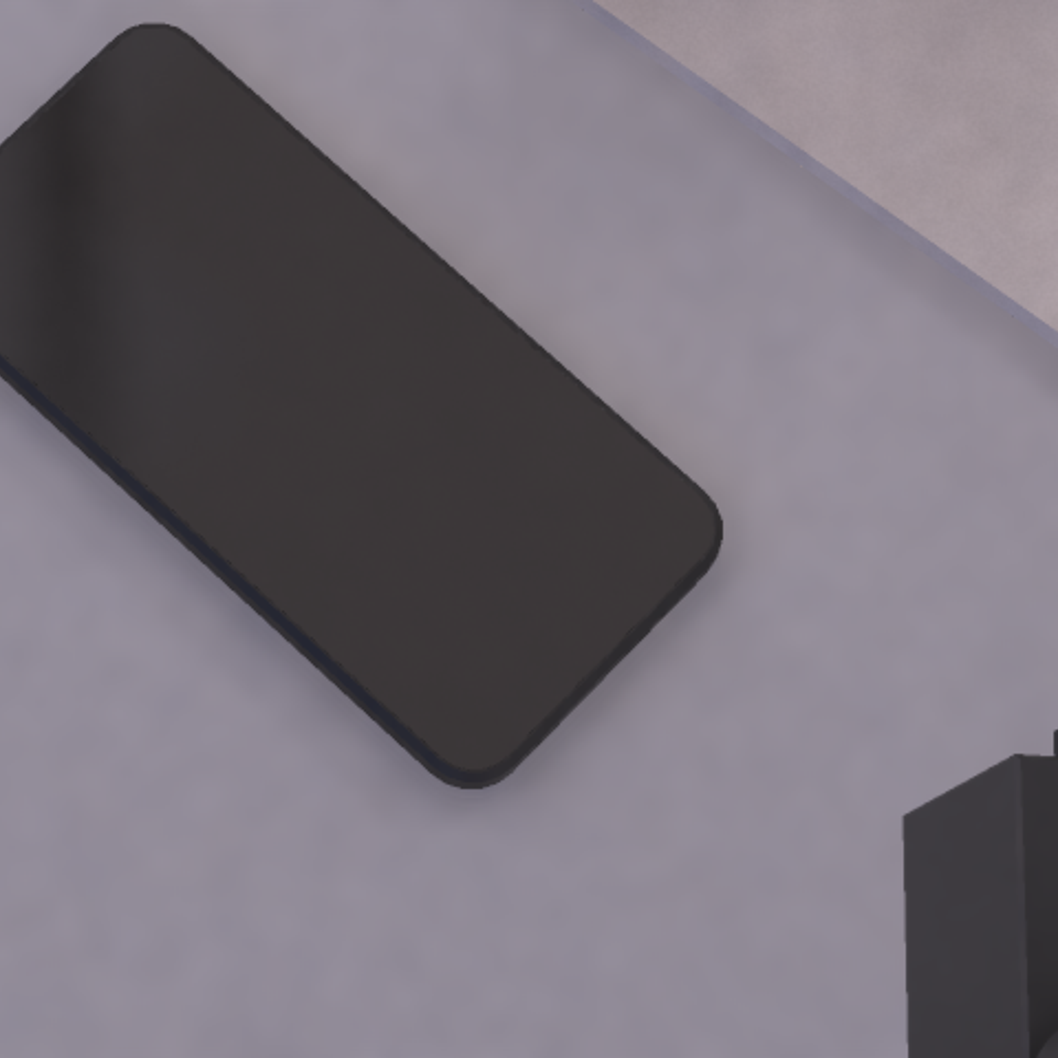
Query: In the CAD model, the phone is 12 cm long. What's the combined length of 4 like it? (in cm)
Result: 48 centimetres
